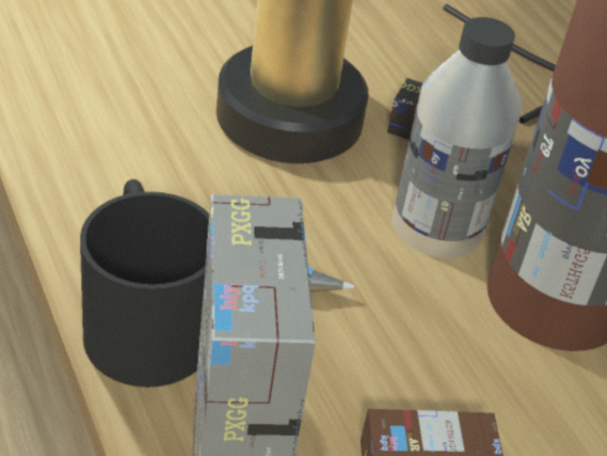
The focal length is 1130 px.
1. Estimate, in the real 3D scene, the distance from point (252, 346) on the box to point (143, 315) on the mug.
163 mm.
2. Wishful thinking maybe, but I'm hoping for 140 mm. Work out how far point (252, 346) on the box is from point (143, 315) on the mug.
163 mm.
